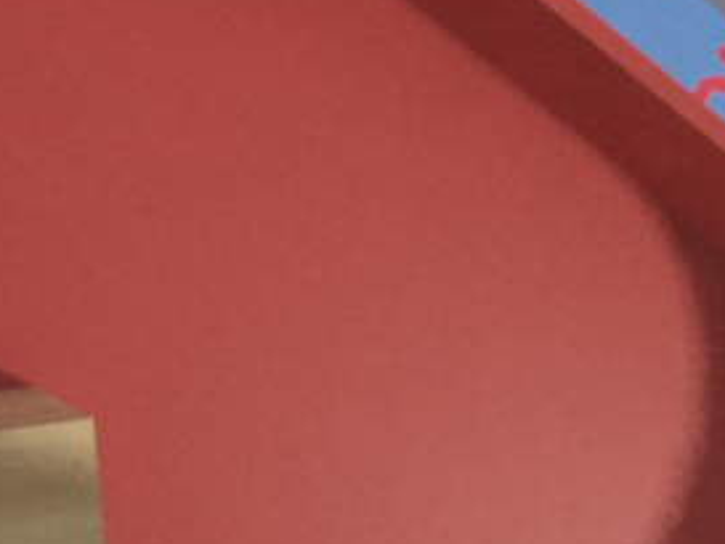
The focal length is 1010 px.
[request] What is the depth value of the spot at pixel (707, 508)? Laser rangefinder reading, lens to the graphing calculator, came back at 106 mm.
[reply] 186 mm
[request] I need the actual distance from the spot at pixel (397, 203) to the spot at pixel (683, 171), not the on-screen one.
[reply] 44 mm
